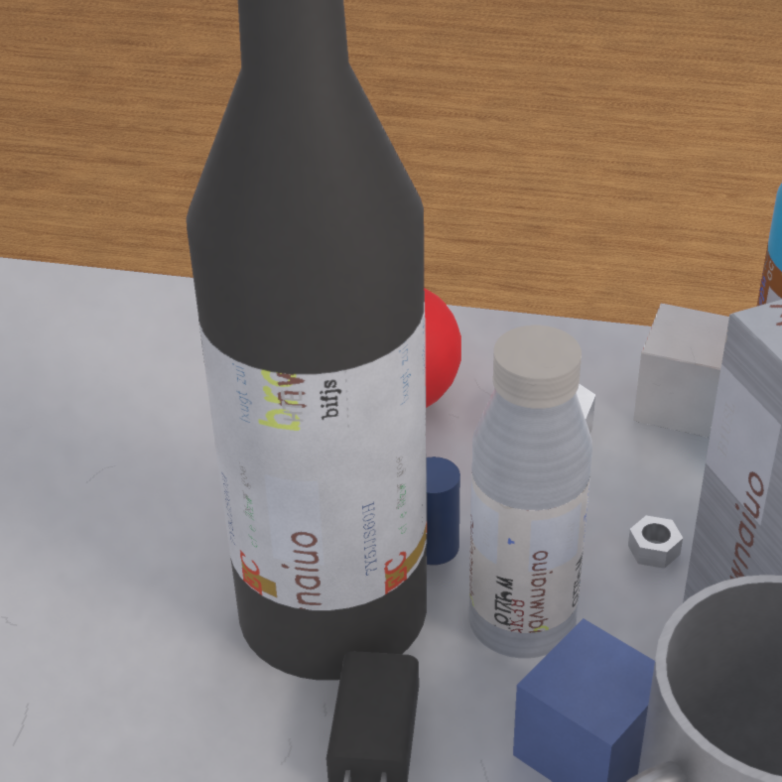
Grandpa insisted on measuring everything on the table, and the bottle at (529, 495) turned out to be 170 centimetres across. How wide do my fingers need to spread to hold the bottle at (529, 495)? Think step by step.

170 centimetres can't be right, so I'll go by the picture.
Distance ~ 50.3 cm
Edges: (471, 489), (588, 494)
Size in the image = sqrt((588 - 471)**2 + (494 - 489)**2) = 117 px
Focal length ~ 1400 px
Physical size = distance * size in the image / focal length = 50.3 * 117 / 1400 = 4.2 cm
